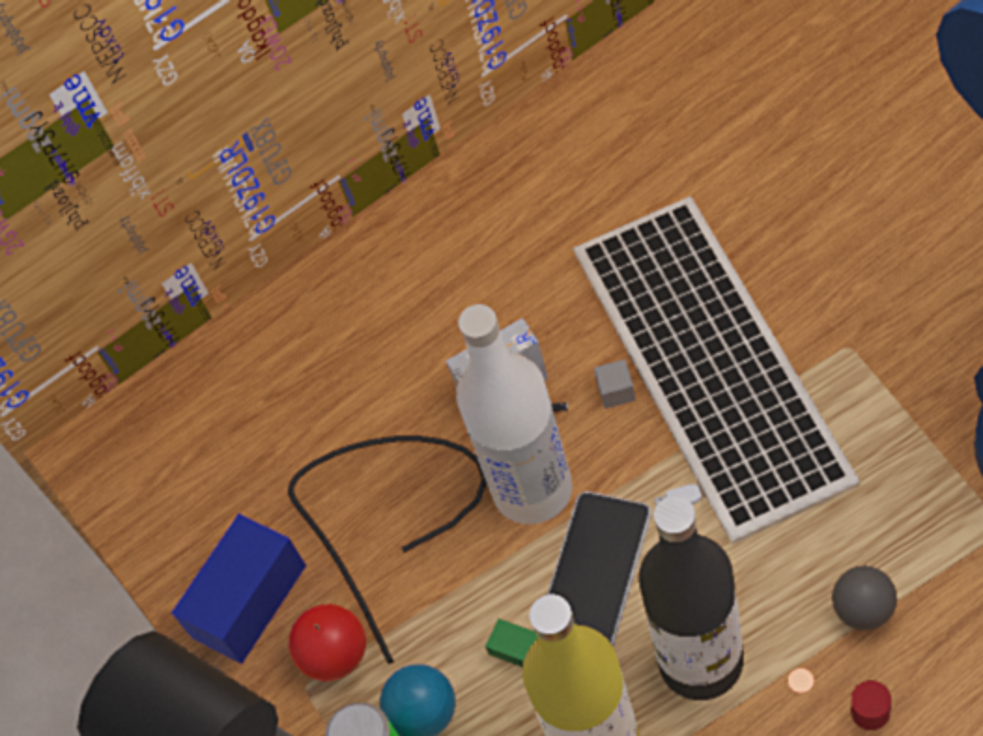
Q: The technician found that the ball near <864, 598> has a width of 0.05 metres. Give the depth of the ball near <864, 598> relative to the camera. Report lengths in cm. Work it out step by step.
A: True size ≈ 5.0 cm (your figure)
Endpoints: (832, 598), (896, 598)
Size in pixels = 896 − 832 = 64 px
Focal length ≈ 1870 px
Distance = focal length × true size ÷ size in pixels = 1870 × 5.0 ÷ 64 = 146.1 cm
